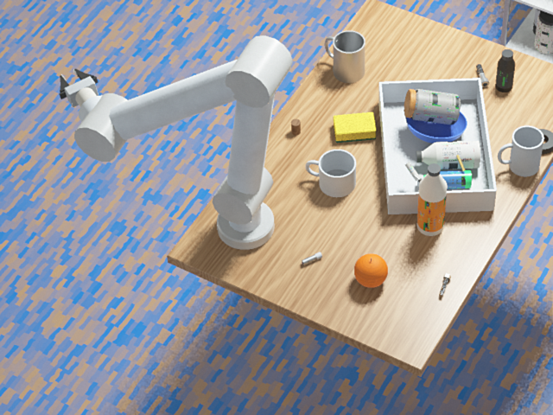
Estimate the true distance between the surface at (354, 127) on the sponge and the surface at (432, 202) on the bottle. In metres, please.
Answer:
0.38 m
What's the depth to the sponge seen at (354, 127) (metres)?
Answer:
3.89 m
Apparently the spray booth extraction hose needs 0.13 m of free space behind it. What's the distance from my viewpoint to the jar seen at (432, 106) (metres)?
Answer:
3.82 m
